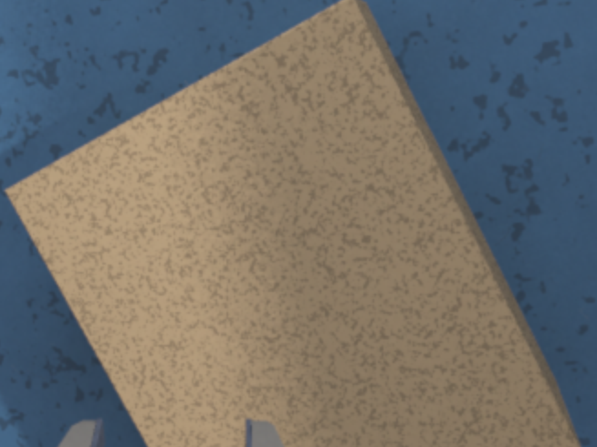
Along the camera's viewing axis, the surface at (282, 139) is 22 centimetres out.
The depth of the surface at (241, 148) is 23 centimetres.
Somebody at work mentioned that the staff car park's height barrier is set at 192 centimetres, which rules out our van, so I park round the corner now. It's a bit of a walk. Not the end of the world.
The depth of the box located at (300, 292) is 23 centimetres.
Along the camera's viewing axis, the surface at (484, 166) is 27 centimetres out.
